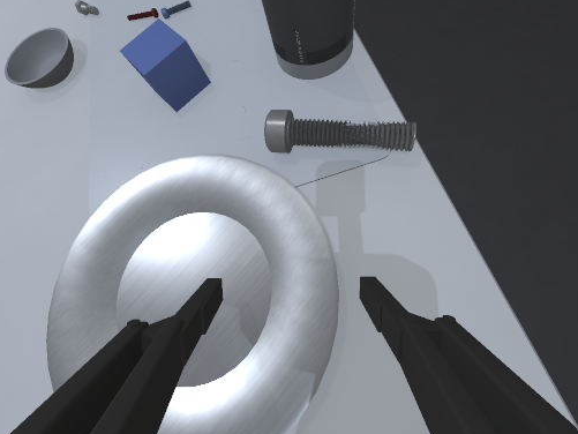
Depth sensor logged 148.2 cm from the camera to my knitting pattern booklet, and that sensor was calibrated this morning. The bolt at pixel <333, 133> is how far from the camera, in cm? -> 18.4
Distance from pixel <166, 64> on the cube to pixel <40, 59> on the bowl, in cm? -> 21.4
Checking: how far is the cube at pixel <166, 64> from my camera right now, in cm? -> 21.4
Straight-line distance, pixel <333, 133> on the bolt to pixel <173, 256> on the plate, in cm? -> 14.8
